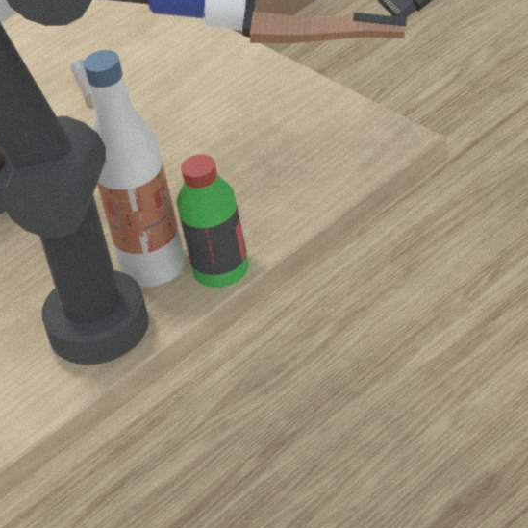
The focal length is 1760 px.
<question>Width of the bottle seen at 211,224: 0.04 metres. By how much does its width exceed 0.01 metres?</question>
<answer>0.03 metres.</answer>
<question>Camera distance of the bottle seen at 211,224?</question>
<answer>About 1.21 metres.</answer>
